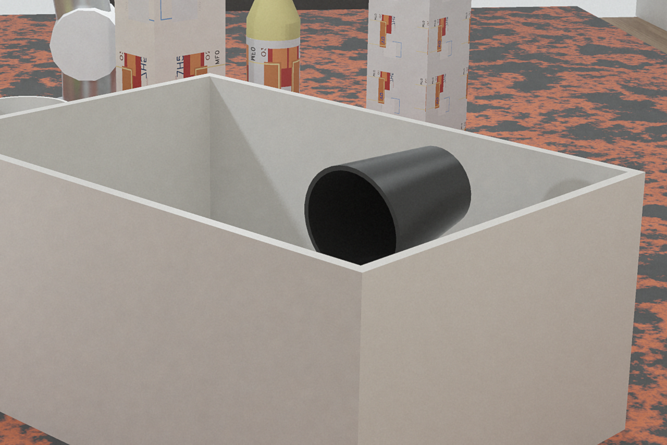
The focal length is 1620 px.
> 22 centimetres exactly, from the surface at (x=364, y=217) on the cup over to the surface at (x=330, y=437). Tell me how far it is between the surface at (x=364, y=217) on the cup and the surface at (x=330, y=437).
22 centimetres
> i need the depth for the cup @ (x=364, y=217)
115.3 centimetres
